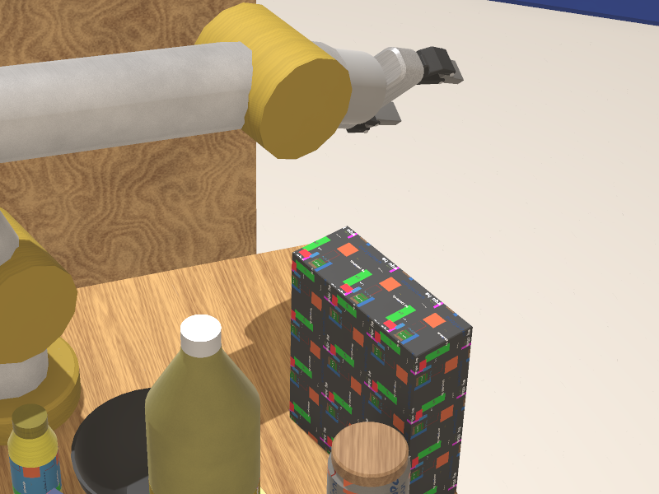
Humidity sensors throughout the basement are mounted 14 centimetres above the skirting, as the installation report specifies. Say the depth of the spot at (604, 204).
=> 305 centimetres
